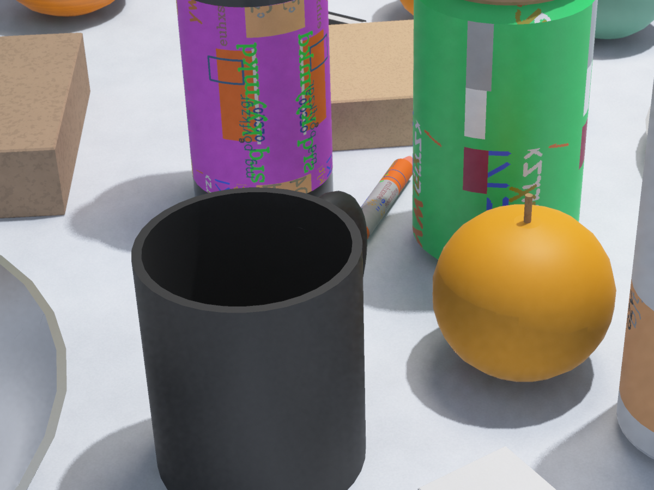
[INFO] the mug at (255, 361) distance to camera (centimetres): 38.5
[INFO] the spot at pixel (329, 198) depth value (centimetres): 44.3
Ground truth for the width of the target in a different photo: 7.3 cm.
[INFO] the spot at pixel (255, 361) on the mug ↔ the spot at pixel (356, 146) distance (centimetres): 24.6
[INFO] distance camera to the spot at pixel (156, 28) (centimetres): 73.9
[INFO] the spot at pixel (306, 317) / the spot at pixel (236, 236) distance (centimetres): 6.5
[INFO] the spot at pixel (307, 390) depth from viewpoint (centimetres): 39.6
